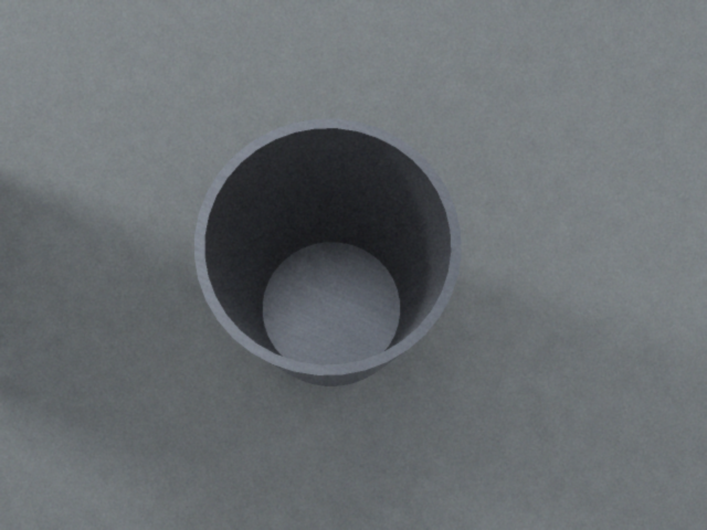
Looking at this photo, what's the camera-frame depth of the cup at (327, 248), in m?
0.458 m
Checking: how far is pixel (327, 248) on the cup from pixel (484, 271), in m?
0.057 m
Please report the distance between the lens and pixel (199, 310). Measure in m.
0.456 m
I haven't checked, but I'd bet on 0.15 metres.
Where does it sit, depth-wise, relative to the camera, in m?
0.456 m
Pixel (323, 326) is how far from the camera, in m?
0.451 m
